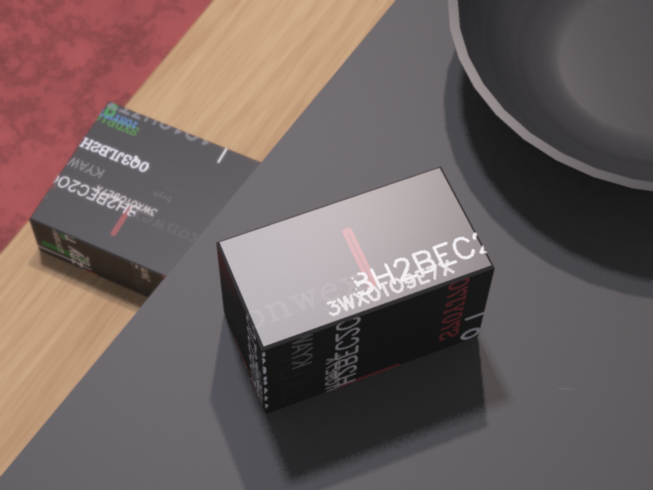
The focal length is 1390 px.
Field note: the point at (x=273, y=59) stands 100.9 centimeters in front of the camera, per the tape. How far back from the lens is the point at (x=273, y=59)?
100.9 centimeters
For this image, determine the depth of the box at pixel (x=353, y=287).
41.6 centimeters
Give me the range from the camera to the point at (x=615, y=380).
45.4 centimeters
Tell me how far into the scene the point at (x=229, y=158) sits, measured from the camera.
91.5 centimeters
